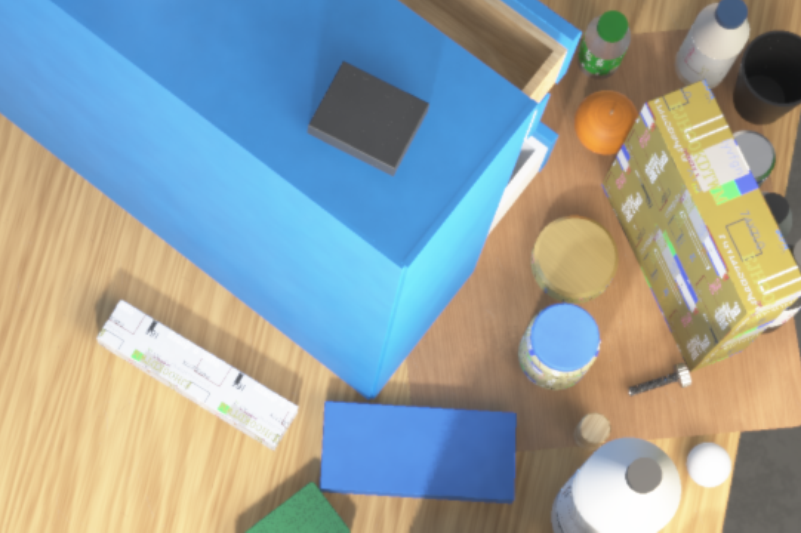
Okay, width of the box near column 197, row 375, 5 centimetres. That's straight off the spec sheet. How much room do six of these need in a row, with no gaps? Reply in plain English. That would be 30 centimetres.
